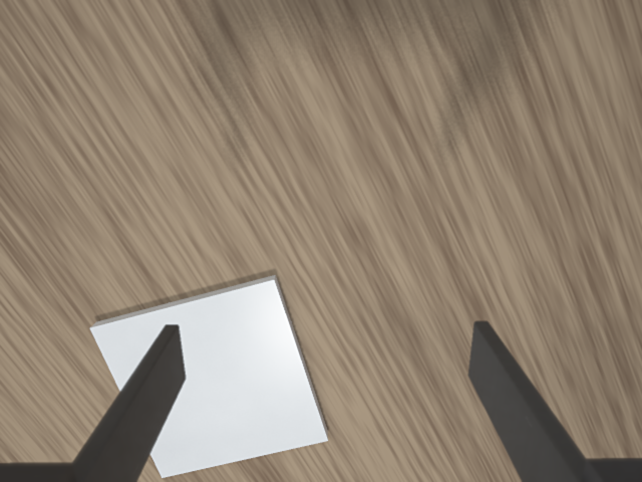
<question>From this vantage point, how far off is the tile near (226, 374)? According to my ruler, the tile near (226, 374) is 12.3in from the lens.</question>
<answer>12.3in.</answer>
